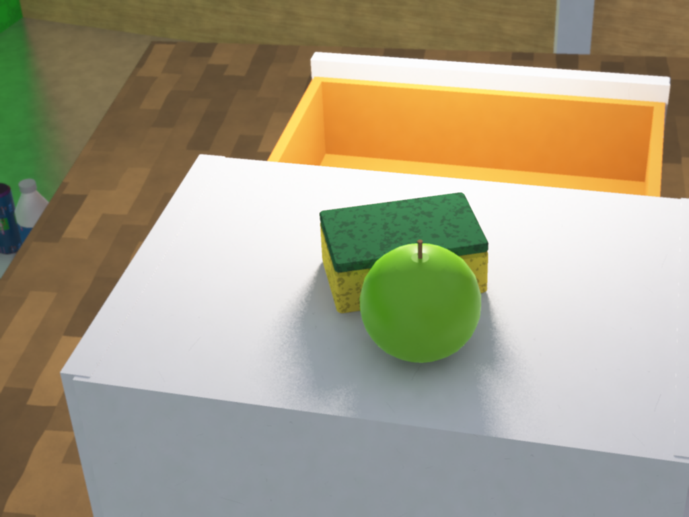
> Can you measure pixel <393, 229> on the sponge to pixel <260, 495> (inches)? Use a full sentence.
A straight line from pixel <393, 229> on the sponge to pixel <260, 495> would be 6.4 in long.
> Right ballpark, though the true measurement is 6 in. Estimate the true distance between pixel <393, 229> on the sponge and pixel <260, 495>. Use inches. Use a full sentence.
Taking depth into account, pixel <393, 229> on the sponge and pixel <260, 495> are 6 in apart.
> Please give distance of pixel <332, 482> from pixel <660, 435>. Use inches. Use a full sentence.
Measured point to point, pixel <332, 482> and pixel <660, 435> are 6.3 in apart.
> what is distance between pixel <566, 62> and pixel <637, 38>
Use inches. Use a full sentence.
From pixel <566, 62> to pixel <637, 38> it is 65.2 in.
